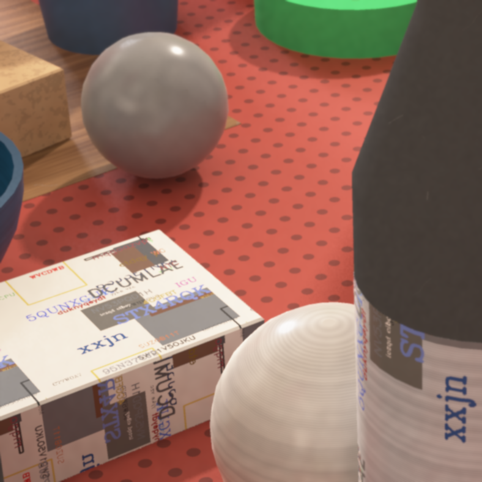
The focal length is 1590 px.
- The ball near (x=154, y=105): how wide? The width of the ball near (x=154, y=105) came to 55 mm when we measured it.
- 55 mm
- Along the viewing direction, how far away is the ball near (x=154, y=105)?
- 589 mm
